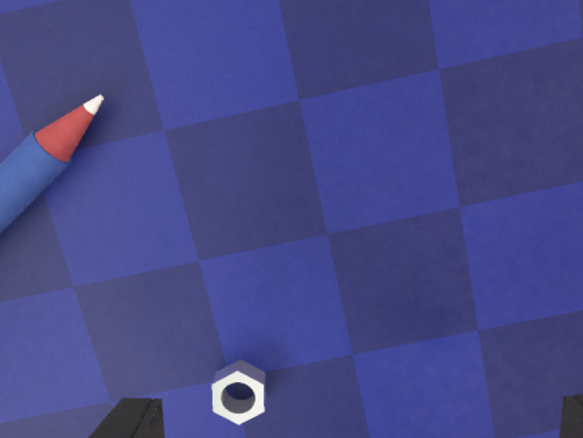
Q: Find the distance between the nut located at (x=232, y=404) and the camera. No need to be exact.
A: Around 7 inches.
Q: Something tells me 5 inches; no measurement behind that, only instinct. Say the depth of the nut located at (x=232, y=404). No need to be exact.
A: Around 7 inches.
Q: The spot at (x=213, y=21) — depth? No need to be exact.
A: Around 6 inches.
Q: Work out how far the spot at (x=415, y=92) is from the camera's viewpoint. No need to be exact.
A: Around 6 inches.
